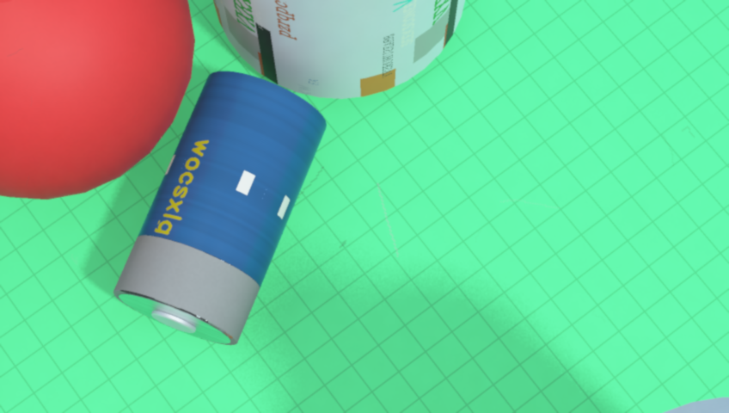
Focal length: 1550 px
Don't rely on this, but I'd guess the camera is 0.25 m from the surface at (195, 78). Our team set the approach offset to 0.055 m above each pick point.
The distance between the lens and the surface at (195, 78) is 0.416 m.
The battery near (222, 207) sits 0.372 m from the camera.
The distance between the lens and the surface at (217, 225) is 0.371 m.
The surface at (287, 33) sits 0.371 m from the camera.
